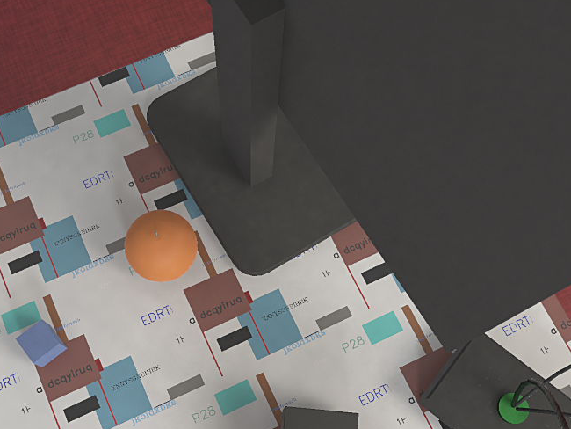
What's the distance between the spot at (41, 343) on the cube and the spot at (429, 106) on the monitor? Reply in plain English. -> Going straight from the spot at (41, 343) on the cube to the spot at (429, 106) on the monitor covers 0.429 m.
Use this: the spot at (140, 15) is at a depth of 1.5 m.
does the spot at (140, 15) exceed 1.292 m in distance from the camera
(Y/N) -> Y
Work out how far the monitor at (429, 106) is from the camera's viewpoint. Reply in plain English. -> The depth of the monitor at (429, 106) is 0.333 m.
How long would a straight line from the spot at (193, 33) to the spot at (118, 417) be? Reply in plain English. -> The direct distance between the spot at (193, 33) and the spot at (118, 417) works out to 1.059 m.
